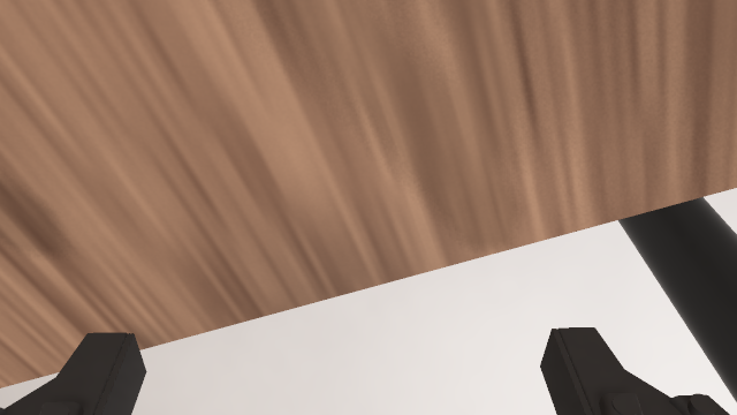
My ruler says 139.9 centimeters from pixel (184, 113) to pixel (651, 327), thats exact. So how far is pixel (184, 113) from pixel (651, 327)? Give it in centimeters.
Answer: 139.9 cm
